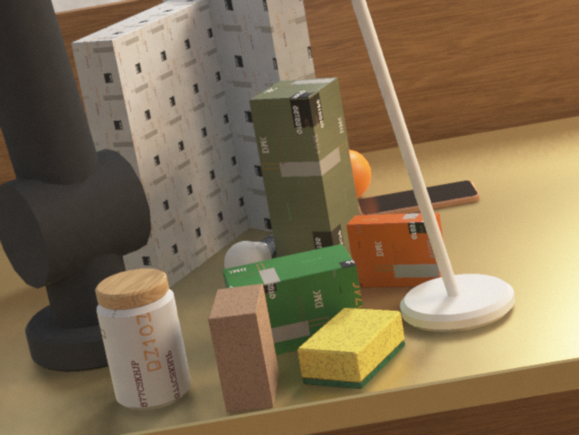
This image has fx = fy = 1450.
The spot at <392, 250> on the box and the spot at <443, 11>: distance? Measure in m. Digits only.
0.6
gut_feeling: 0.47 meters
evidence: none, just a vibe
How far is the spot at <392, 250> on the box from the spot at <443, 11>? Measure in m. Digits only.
0.6
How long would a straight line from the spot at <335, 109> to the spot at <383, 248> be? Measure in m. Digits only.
0.17
